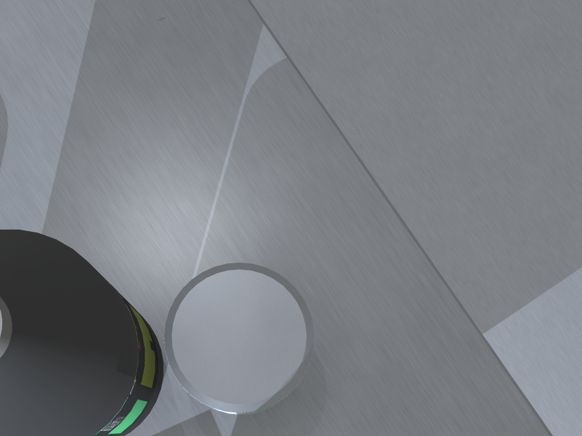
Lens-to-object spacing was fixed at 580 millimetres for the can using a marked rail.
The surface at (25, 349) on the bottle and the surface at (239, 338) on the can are 187 millimetres apart.
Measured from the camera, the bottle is 408 millimetres away.
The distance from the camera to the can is 580 millimetres.
